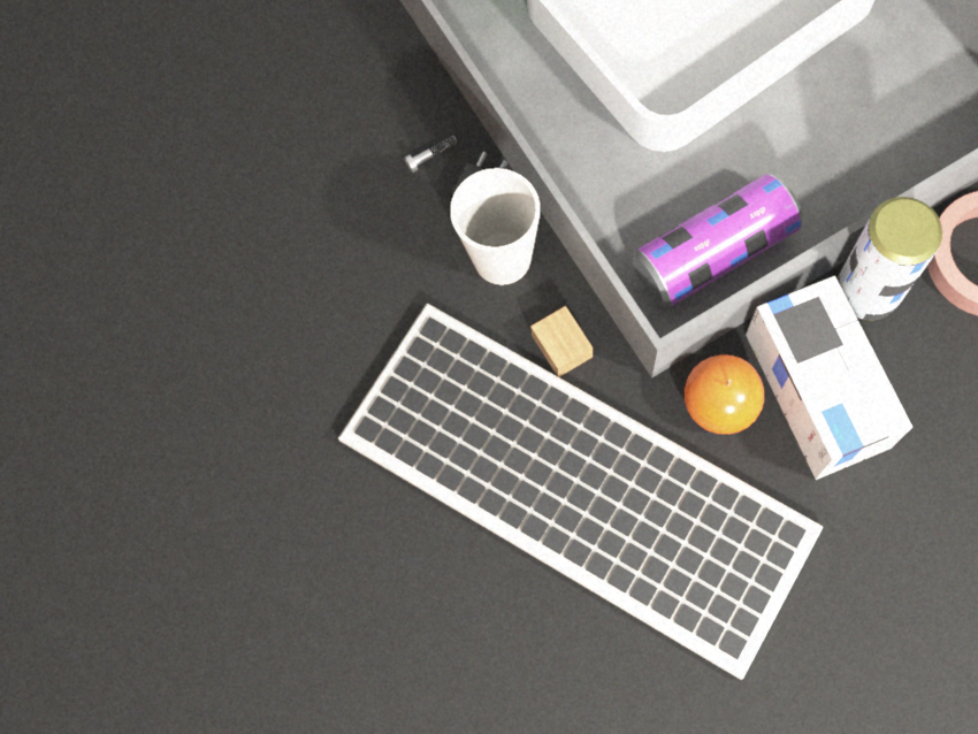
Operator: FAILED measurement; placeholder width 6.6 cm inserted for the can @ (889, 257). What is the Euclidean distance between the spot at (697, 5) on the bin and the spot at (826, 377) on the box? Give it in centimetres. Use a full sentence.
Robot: The vector from the spot at (697, 5) on the bin to the spot at (826, 377) on the box has a length of 37.4 cm.
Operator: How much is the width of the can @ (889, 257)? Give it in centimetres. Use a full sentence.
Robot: Measured across, the can @ (889, 257) comes to 5.1 cm.
